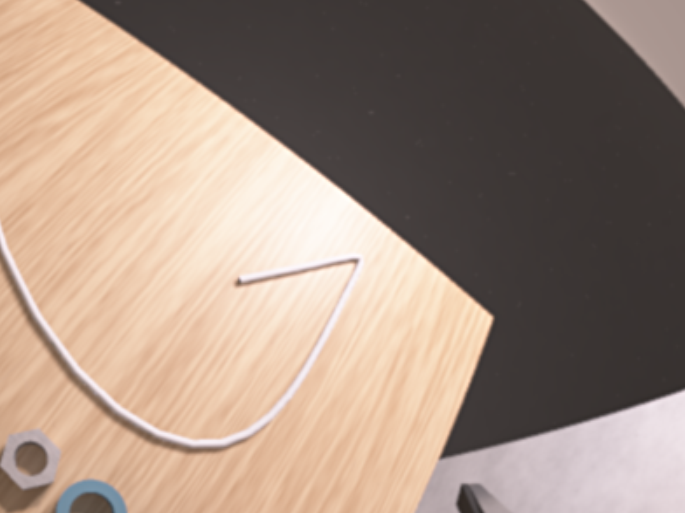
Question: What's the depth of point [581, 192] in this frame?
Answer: 94.6 inches.

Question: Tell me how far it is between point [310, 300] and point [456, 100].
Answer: 75 inches.

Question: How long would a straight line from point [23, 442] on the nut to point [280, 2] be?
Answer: 77.9 inches.

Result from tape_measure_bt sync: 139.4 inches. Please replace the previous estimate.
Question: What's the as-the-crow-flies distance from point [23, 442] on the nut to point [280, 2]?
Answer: 139.4 inches.

